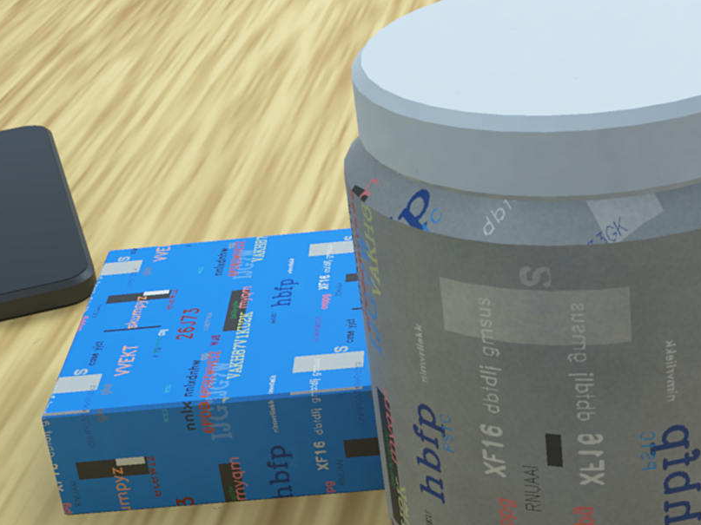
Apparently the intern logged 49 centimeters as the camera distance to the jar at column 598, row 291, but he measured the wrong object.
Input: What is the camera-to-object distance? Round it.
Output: 25 centimeters
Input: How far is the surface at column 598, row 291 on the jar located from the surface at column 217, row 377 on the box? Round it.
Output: 11 centimeters
